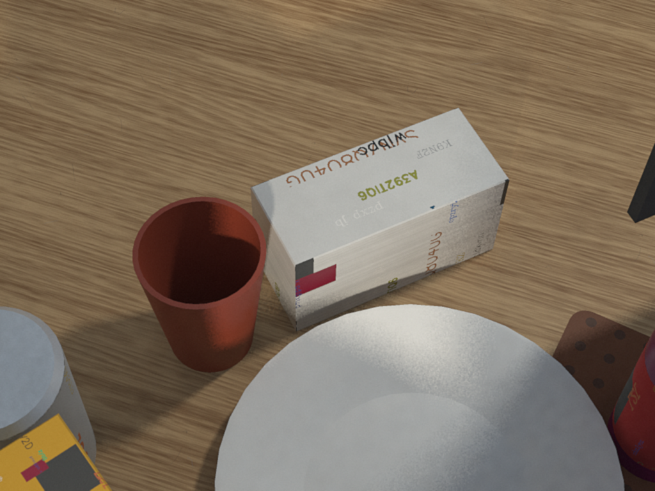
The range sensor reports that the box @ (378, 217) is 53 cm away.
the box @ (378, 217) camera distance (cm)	53
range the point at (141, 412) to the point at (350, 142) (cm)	19
